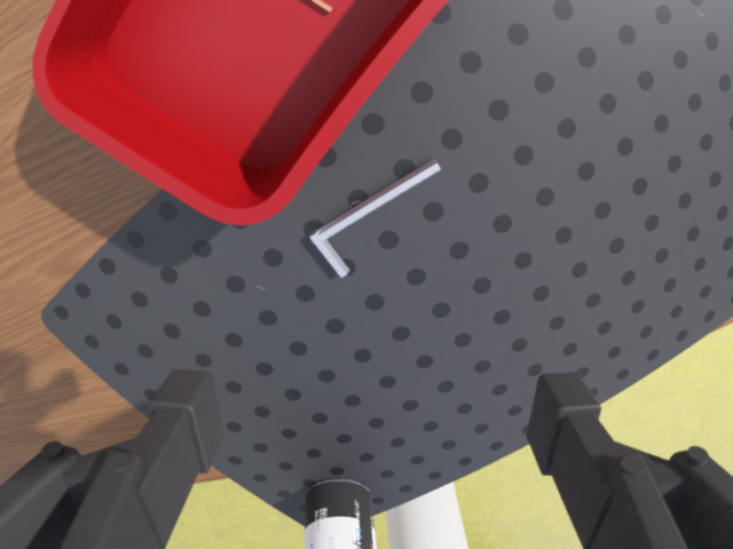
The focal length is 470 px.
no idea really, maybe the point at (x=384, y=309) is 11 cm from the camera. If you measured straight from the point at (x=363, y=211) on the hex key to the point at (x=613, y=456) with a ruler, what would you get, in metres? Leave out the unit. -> 0.174
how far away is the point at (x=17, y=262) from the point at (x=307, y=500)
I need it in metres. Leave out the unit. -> 0.266
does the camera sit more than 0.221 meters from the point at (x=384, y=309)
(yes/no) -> Yes
